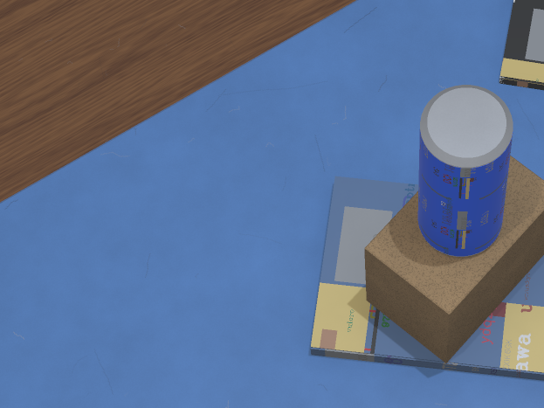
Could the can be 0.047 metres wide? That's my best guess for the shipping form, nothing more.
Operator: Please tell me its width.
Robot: 0.051 metres
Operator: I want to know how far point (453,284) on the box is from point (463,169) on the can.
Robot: 0.129 metres
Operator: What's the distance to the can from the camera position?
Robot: 1.096 metres
